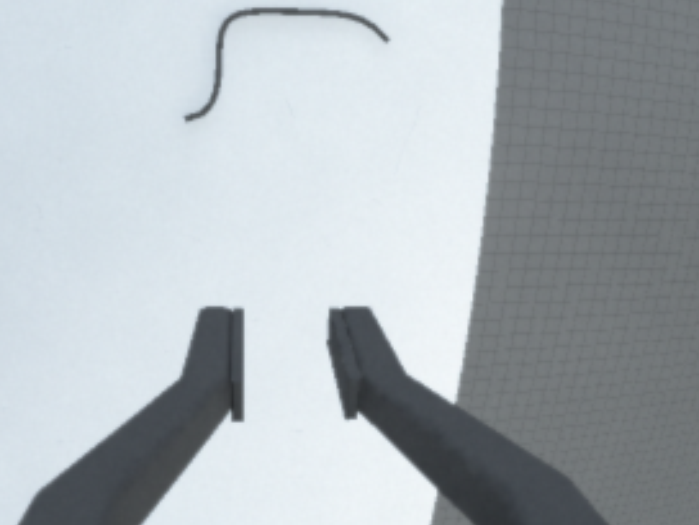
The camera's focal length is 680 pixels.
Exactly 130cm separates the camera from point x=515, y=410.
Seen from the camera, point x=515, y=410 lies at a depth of 130cm.
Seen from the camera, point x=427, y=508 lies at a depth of 54cm.
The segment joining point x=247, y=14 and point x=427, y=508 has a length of 40cm.
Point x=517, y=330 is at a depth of 123cm.
